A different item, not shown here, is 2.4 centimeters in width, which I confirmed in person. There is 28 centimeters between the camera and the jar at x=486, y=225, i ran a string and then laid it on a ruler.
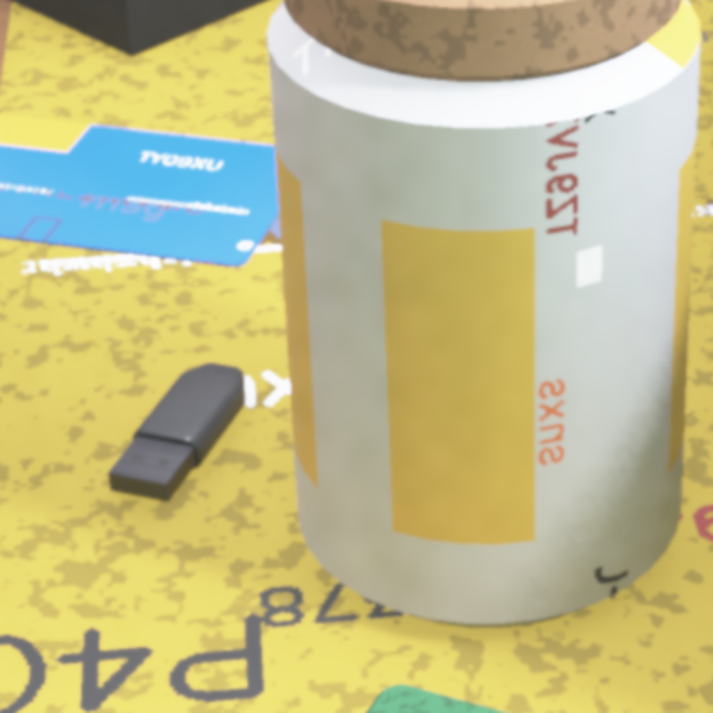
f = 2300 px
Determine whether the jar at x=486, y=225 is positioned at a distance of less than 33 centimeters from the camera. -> yes
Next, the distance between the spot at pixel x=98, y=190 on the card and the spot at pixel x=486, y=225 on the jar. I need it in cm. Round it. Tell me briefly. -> Straight line: 16 centimeters.
